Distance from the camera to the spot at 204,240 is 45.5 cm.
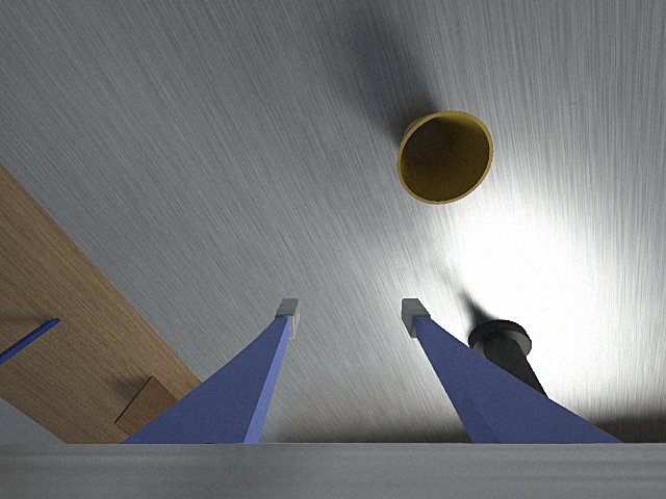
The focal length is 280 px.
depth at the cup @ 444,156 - 33.1 cm
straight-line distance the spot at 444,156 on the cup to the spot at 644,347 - 44.7 cm
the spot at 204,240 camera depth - 45.5 cm
